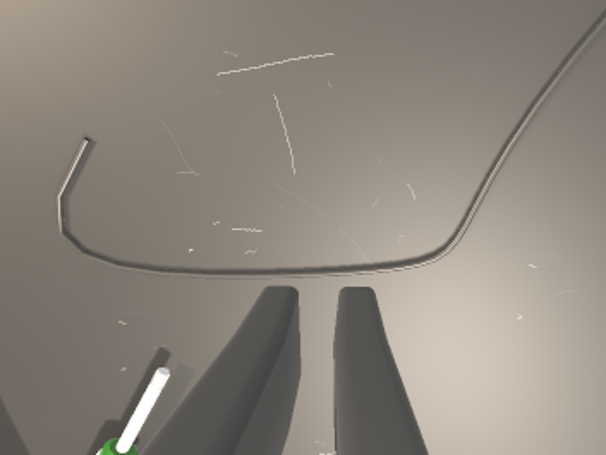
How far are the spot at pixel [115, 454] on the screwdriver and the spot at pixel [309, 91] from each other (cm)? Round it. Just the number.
23

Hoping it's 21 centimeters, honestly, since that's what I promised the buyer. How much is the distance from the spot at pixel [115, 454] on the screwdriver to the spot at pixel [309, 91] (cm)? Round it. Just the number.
23

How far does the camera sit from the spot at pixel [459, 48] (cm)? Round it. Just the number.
25

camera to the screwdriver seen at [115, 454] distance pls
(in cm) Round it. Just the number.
33

